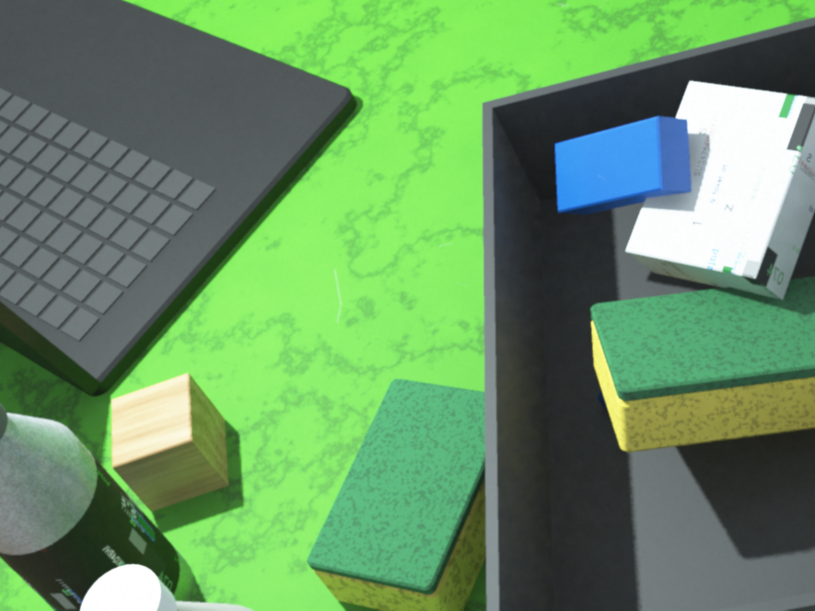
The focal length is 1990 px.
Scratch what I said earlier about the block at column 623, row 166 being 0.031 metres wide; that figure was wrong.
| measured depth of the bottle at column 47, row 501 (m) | 0.837 |
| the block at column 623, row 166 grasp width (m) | 0.035 |
